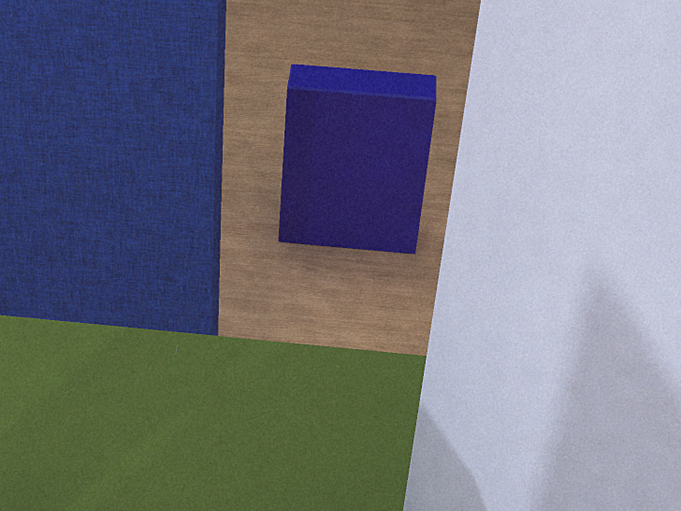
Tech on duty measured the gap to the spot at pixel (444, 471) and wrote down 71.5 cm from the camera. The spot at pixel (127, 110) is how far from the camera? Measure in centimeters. Around 192 cm
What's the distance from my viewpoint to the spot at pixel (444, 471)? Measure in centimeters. 71.5 cm
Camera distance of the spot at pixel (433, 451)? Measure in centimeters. Around 73.2 cm
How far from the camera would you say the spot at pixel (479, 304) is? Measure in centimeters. Around 64 cm
